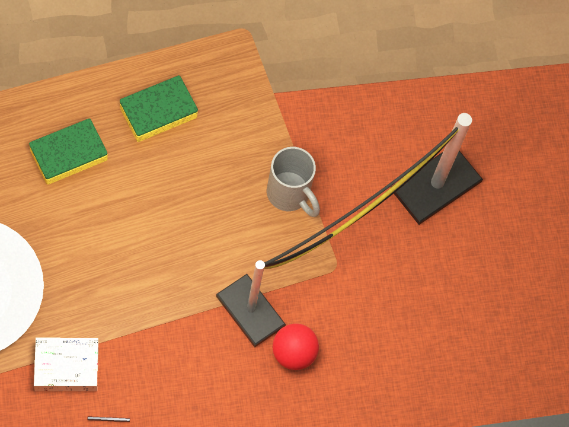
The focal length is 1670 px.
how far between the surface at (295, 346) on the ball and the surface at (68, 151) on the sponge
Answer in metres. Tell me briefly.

Around 0.45m, point to point.

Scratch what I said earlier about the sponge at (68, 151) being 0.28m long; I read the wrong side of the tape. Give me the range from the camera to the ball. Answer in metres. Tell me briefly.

2.36m, roughly.

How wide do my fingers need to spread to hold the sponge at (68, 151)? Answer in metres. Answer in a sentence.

It measures about 0.07m.

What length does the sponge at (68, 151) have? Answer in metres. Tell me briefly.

close to 0.1m

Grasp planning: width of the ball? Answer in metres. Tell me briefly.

roughly 0.06m

